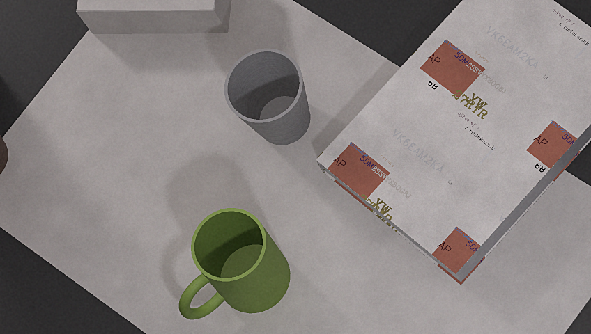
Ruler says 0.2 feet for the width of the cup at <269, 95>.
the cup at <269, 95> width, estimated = 0.2 feet
